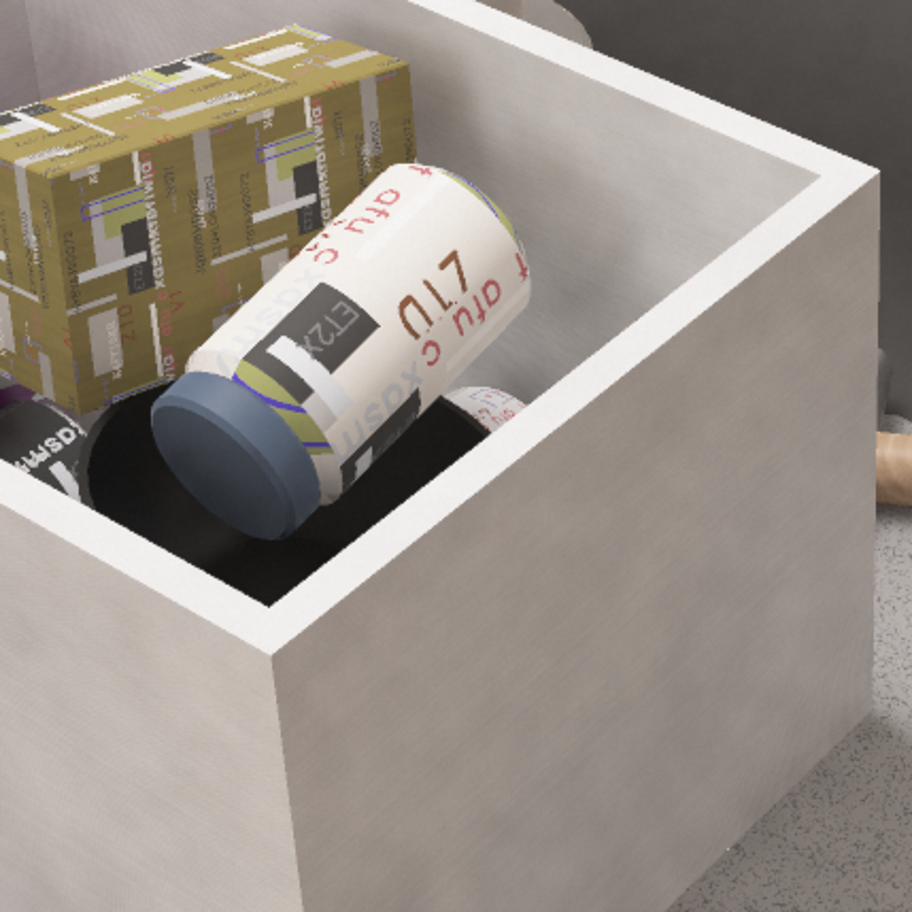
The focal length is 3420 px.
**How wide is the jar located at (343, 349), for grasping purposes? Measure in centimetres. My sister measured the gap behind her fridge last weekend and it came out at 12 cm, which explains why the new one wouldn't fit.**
5.9

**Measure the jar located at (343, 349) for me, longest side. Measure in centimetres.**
12.3

